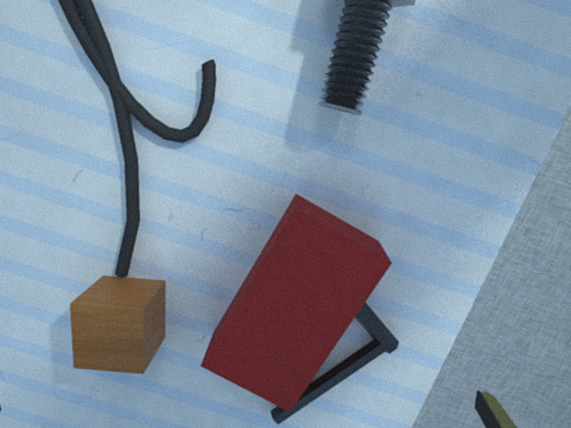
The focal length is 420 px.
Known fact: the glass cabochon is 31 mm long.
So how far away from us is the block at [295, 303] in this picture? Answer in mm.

186 mm

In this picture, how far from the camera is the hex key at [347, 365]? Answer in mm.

219 mm

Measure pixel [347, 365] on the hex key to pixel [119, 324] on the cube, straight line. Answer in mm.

115 mm

